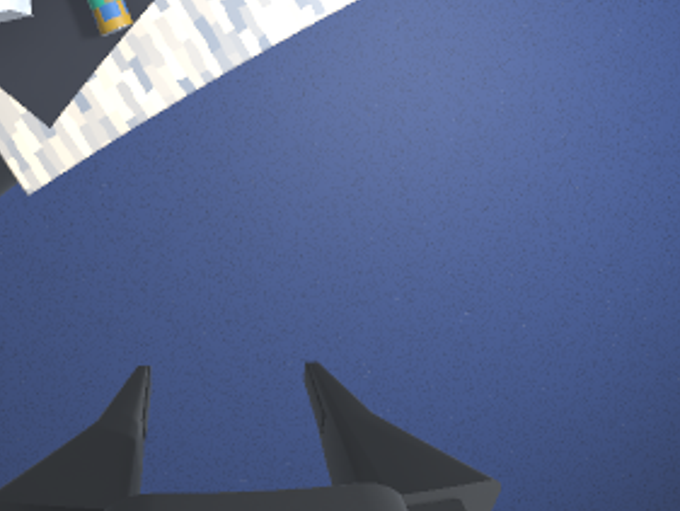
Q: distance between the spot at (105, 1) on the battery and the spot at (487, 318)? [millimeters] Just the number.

1312

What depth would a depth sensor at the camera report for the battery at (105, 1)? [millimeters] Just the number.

340

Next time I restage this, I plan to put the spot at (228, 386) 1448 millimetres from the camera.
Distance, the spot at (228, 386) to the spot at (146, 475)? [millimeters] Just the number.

383

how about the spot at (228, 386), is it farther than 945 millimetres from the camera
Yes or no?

Yes

